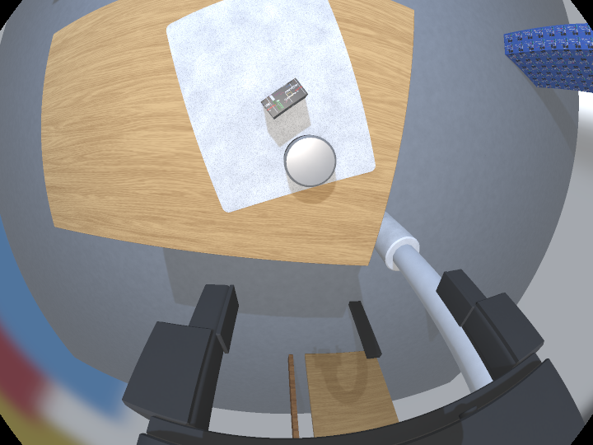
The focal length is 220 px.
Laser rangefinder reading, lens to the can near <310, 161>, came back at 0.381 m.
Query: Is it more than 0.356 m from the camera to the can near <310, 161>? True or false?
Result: true
